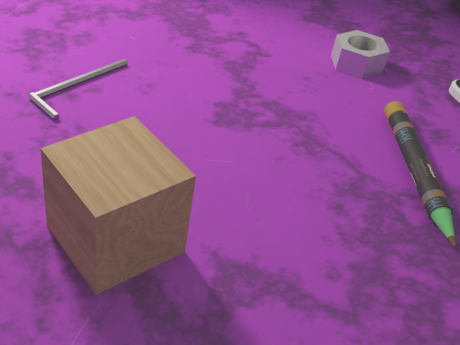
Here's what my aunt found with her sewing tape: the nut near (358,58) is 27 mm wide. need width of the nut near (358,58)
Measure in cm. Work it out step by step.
Actual size ≈ 2.7 cm (your figure)
Answer: 2.7 cm
